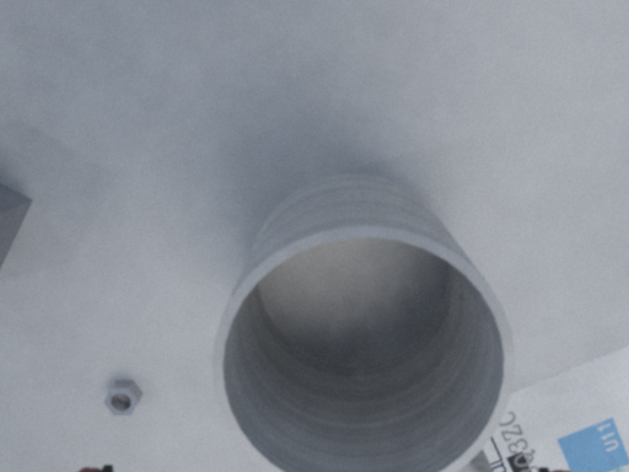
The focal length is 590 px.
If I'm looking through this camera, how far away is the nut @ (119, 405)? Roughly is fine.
0.26 m.
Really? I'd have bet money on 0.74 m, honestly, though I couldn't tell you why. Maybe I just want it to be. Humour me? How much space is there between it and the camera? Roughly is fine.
Somewhere near 0.26 m.
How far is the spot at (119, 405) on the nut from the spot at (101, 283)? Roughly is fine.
Just about 0.05 m.
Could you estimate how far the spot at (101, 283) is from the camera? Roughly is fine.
The camera is 0.24 m from the spot at (101, 283).
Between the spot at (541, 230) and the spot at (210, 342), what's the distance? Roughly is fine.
Roughly 0.14 m in a straight line.
